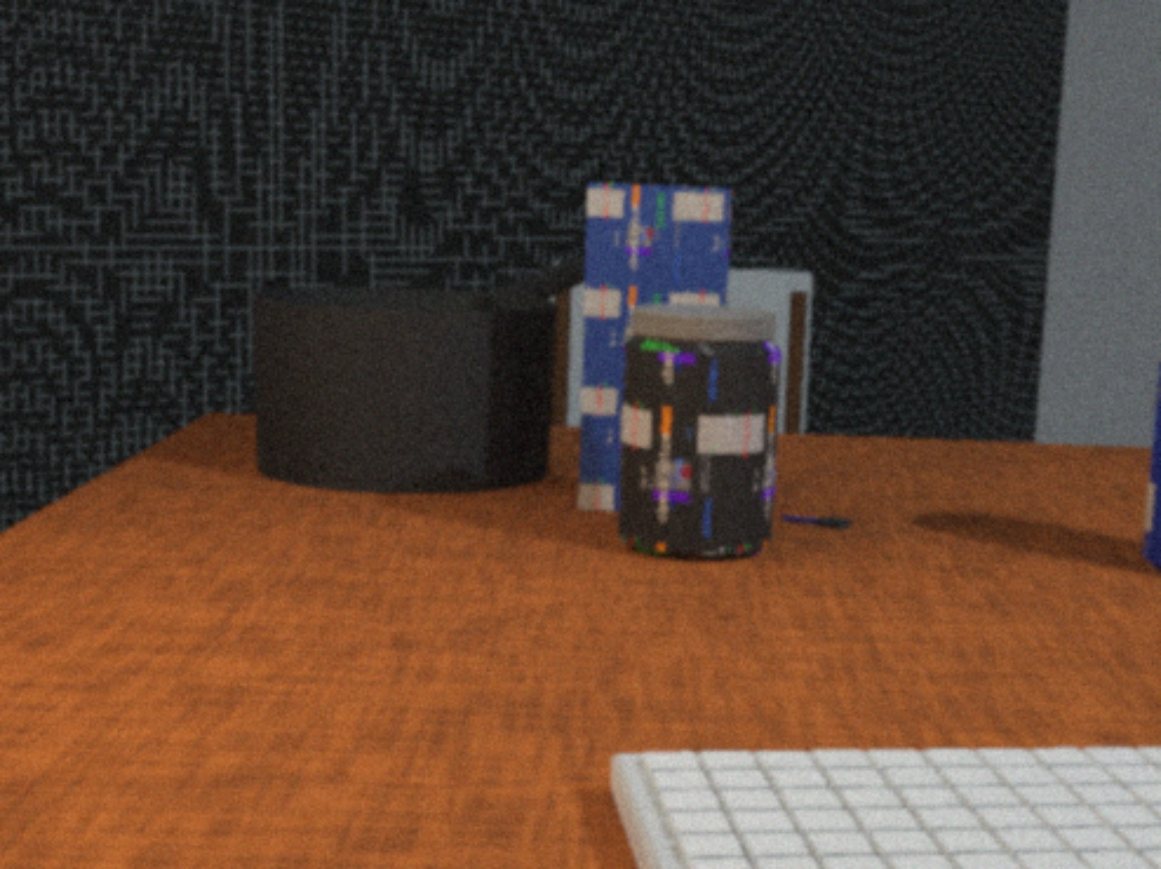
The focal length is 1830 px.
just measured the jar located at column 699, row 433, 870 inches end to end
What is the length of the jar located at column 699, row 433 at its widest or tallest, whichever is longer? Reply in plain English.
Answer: About 5.3 inches, going by the photo. Is 870 inches a typo?
